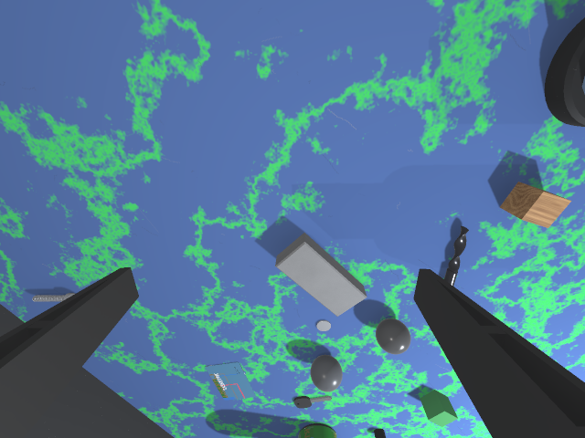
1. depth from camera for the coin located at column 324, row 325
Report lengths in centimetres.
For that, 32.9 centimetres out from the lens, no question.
32.9 centimetres, as you mentioned.
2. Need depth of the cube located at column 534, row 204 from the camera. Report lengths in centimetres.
That's 22.1 centimetres.
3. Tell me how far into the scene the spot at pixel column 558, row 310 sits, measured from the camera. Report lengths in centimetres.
It's 30.8 centimetres away.
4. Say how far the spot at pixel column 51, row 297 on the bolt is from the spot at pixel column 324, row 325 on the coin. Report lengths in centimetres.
It comes to 34.3 centimetres.
